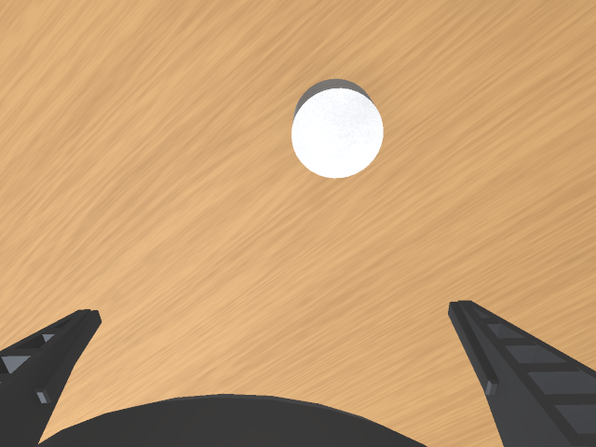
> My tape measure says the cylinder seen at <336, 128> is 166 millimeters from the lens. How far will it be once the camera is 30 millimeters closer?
136 millimeters
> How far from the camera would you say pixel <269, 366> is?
260 millimeters
